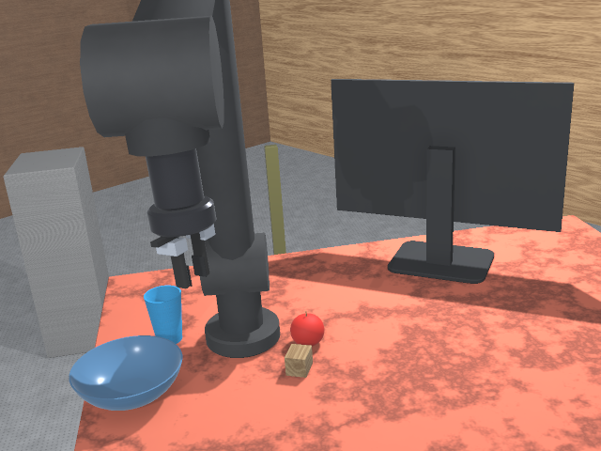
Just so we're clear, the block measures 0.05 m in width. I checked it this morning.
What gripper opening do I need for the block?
0.05 m
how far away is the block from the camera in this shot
about 1.186 m
